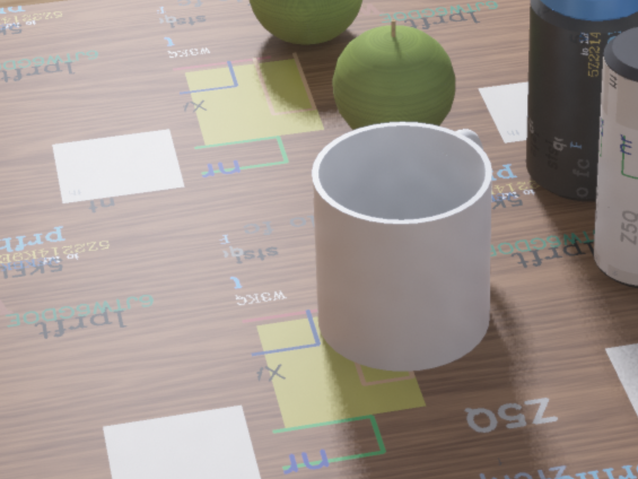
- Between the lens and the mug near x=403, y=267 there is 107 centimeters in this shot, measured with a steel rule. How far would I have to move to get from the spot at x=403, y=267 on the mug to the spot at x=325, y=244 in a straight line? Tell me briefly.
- Straight line: 4 centimeters.
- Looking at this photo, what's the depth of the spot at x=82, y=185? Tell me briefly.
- Depth: 125 centimeters.
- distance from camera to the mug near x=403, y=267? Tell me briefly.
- The stated value is 107 centimeters.
